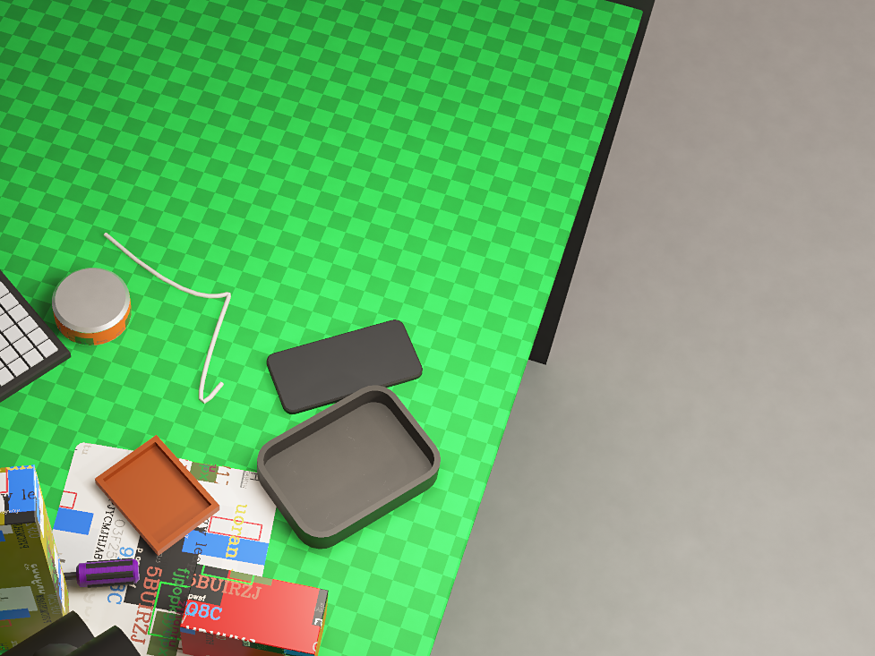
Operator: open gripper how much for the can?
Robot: 0.08 m
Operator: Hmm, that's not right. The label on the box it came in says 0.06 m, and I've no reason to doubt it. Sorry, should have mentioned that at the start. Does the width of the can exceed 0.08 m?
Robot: nope
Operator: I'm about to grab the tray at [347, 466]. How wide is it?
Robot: 0.13 m
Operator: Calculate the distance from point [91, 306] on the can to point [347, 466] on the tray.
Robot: 0.24 m
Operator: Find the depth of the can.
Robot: 1.27 m
